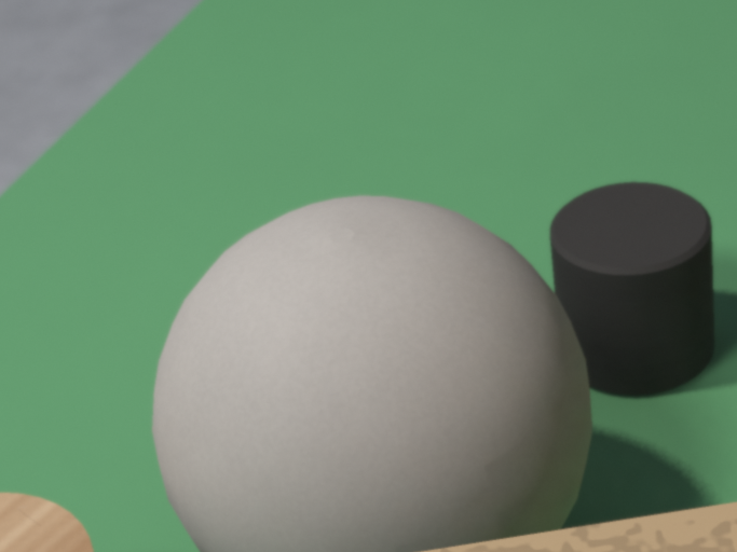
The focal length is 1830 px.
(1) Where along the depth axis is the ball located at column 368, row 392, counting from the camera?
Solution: 24.6 cm
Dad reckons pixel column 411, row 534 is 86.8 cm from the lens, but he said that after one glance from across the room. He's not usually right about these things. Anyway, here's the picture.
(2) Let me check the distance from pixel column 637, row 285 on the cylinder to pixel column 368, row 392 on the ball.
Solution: 8 cm
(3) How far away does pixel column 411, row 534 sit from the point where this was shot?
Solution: 24.9 cm
